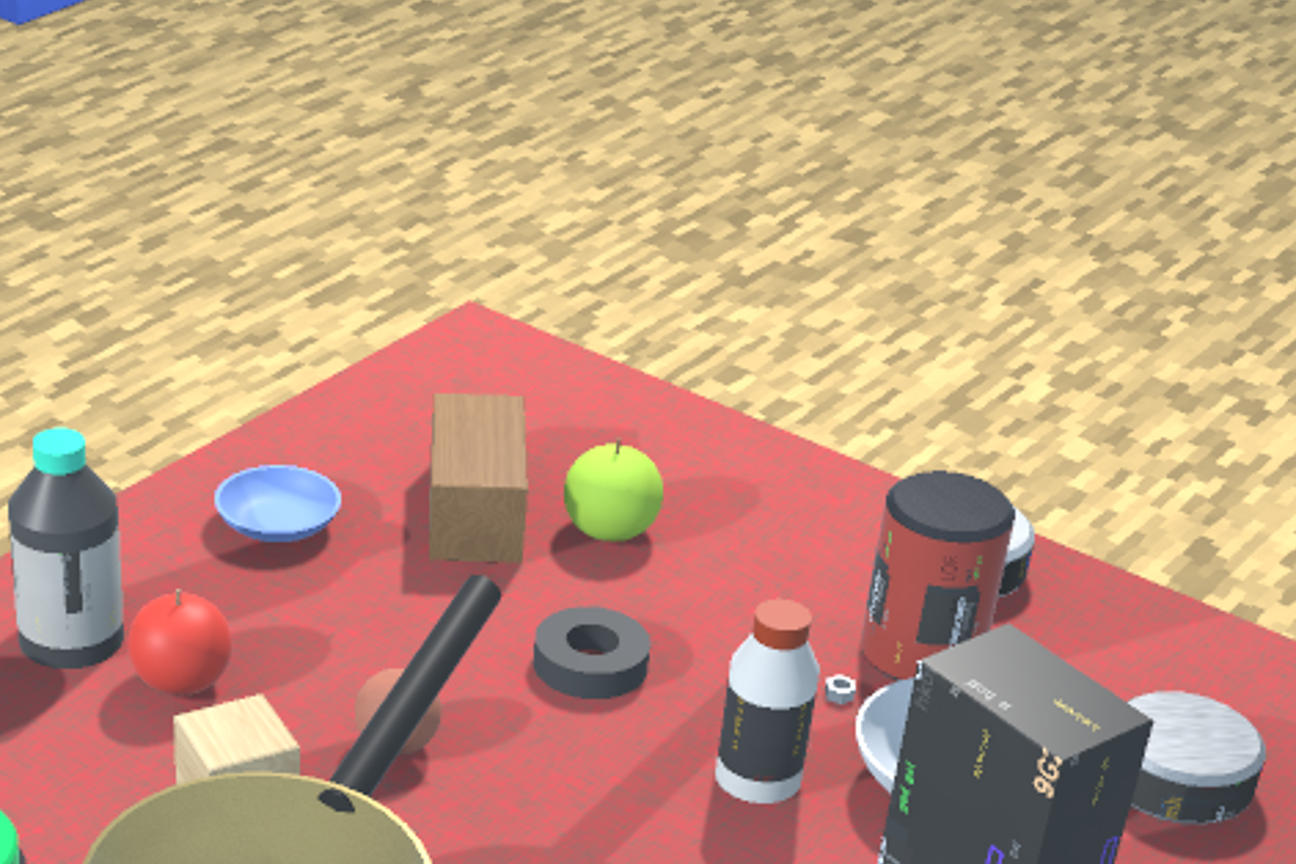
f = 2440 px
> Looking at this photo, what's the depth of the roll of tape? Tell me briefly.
The camera is 1433mm from the roll of tape.
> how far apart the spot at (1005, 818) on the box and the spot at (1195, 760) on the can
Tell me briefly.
About 237mm apart.
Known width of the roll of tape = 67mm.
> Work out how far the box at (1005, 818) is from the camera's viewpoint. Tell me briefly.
That's 1169mm.
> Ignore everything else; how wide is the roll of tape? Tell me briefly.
67mm wide.
